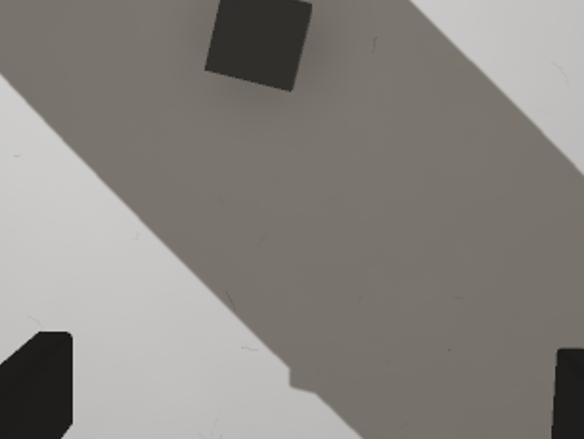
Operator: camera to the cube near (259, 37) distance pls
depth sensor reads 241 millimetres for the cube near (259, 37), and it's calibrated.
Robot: 241 millimetres.
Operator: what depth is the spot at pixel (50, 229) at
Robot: Around 298 millimetres.
